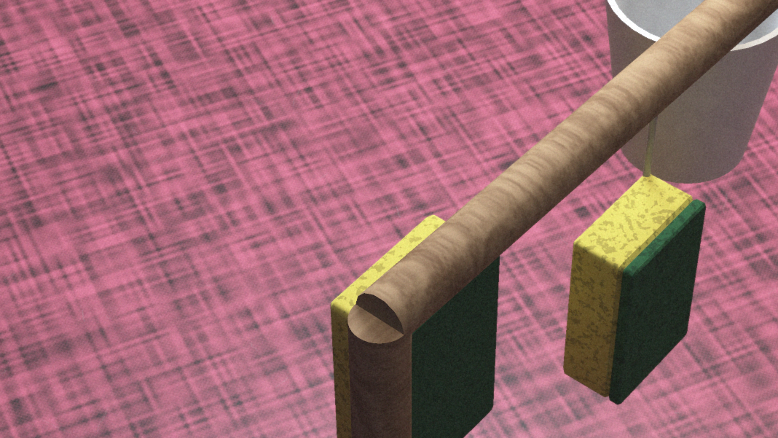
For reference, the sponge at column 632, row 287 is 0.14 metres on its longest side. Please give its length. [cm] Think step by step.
Physical size = 14.0 cm (as stated)
There's nothing to calculate: the length is 14.0 cm.
